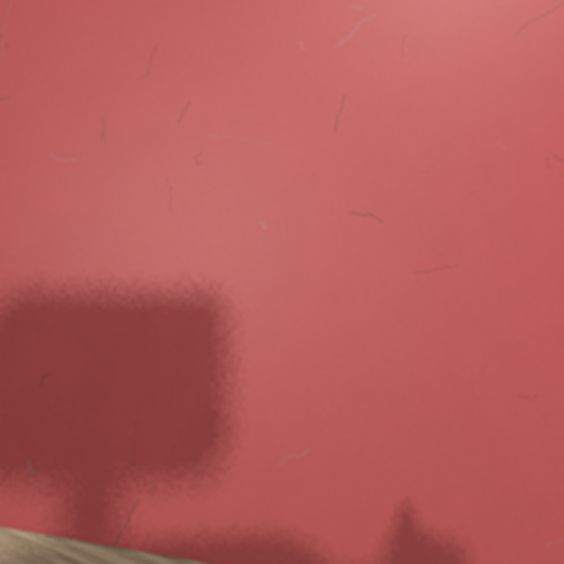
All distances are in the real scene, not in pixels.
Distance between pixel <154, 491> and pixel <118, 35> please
Straight line: 124 millimeters.
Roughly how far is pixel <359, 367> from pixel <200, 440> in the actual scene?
They're about 48 millimeters apart.
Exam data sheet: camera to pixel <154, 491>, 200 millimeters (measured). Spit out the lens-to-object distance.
The depth is 200 millimeters.
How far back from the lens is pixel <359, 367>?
The depth is 209 millimeters.
